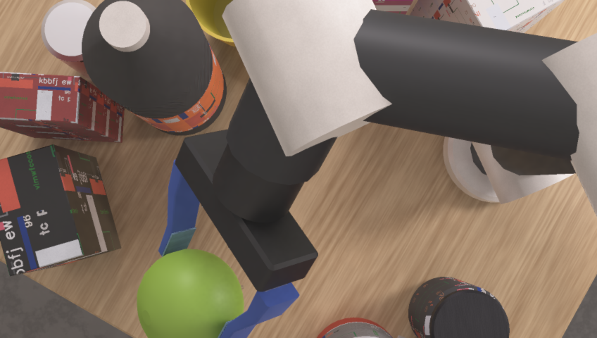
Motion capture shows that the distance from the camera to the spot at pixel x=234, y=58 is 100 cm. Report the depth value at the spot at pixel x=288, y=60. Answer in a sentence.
The depth is 51 cm.

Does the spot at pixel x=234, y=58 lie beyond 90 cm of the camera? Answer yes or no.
yes

